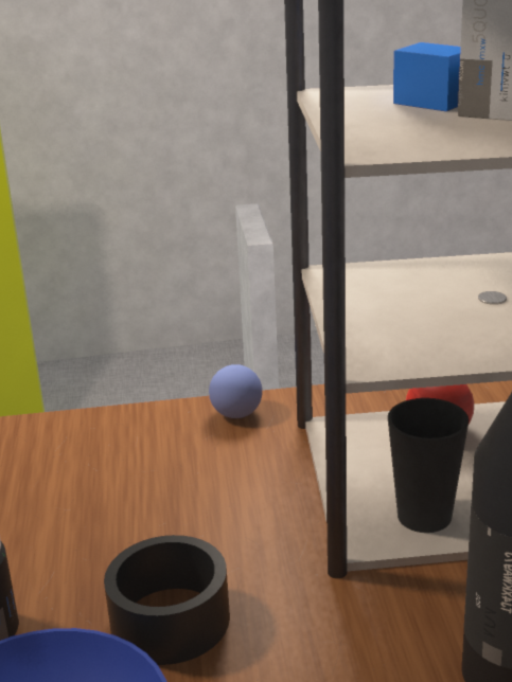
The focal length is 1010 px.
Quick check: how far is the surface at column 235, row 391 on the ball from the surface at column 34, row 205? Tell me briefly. Approximately 83.4 in.
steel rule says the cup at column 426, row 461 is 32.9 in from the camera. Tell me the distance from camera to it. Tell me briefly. The stated value is 32.9 in.
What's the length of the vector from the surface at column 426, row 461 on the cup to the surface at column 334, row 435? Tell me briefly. I get 4 in.
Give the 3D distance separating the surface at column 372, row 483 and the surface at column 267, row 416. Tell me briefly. Straight line: 6.8 in.
